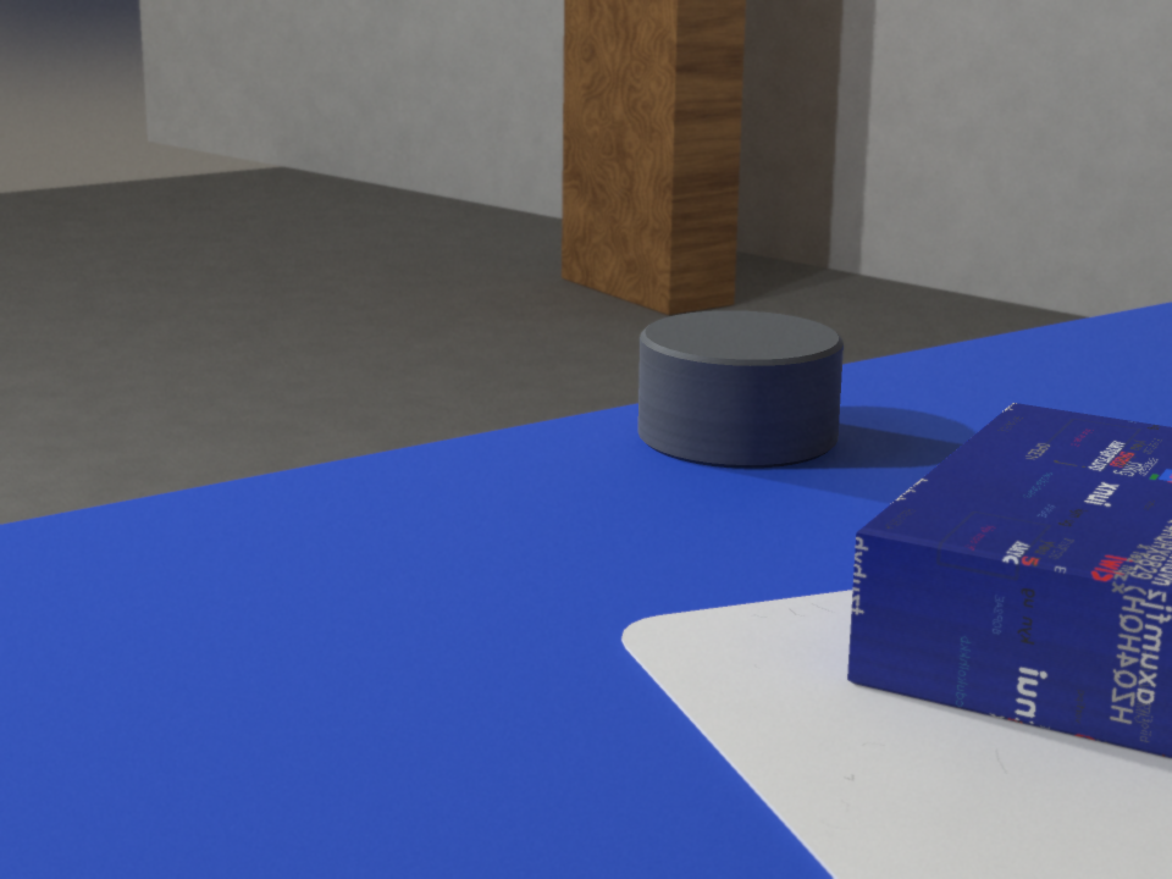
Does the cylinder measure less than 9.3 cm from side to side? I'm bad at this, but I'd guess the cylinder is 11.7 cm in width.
yes
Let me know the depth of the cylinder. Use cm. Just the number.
40.5
